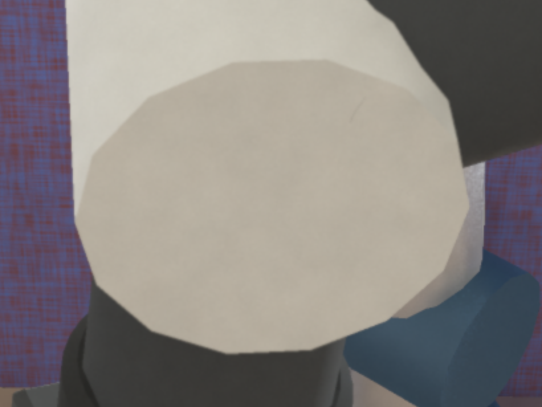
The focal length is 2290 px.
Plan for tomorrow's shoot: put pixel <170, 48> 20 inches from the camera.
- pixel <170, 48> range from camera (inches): 14.4
